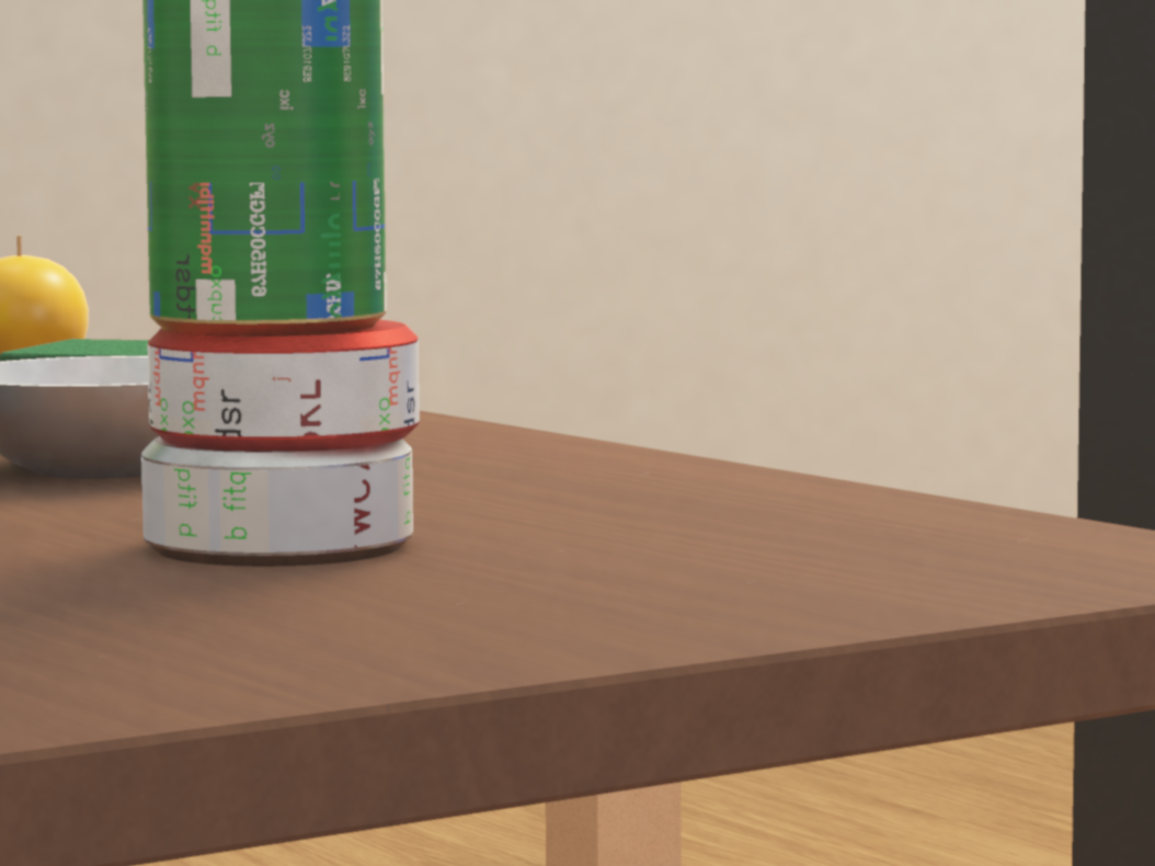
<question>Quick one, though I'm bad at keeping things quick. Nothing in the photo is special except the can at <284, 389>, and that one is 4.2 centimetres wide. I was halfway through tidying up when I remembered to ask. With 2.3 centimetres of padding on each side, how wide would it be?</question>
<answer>8.8 centimetres.</answer>
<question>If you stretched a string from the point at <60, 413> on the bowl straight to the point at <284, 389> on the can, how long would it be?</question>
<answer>25.9 centimetres.</answer>
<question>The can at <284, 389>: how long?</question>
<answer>10.1 centimetres.</answer>
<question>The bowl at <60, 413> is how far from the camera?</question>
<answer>141.9 centimetres.</answer>
